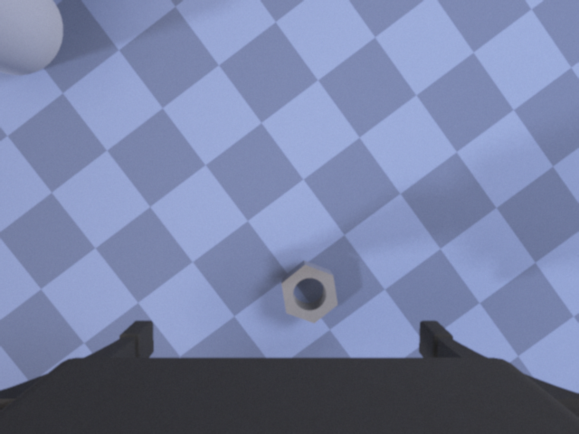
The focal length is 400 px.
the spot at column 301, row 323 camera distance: 8.3 inches
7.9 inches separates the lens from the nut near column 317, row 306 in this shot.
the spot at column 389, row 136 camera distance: 8.1 inches
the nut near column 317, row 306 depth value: 7.9 inches
